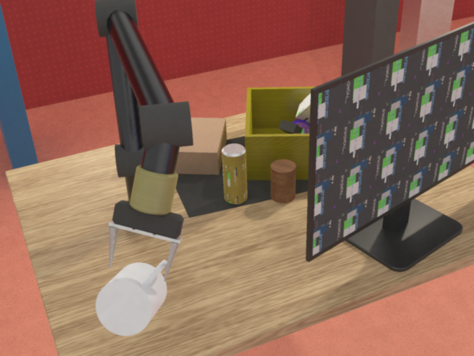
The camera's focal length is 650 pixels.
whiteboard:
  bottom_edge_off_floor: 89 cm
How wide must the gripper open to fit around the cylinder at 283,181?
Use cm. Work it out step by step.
Depth ≈ 144.7 cm
Opposite edges: (270, 181), (295, 181)
Span in the image = 295 - 270 = 25 px
Actual span = depth · span in the image / focal length = 144.7 · 25 / 650 = 5.6 cm
